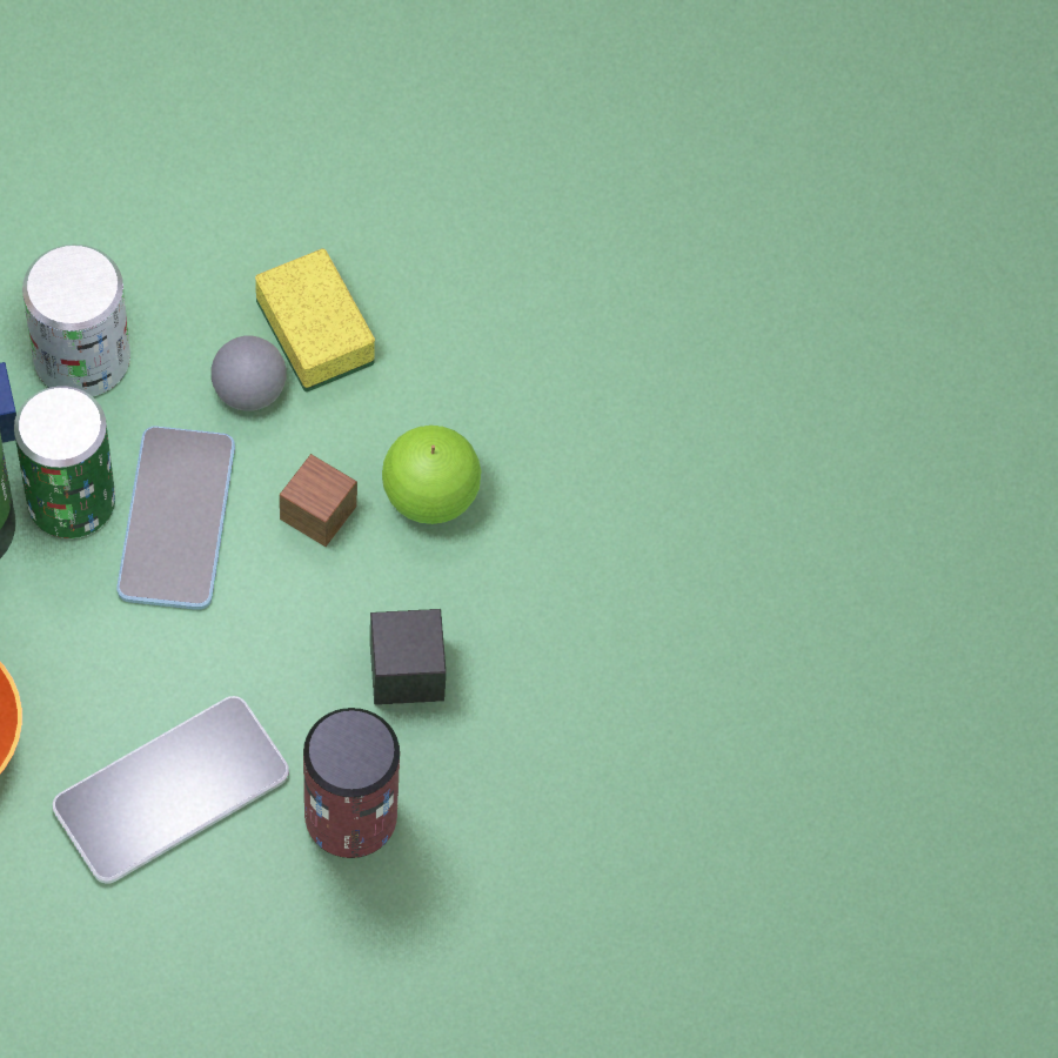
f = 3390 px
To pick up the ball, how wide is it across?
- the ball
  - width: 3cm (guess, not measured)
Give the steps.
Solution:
Distance: about 252.8 cm
Edges: (211, 373), (285, 373)
Span in the image = 285 - 211 = 74 px
Actual span = distance * span in the image / focal length = 252.8 * 74 / 3390 = 5.5 cm
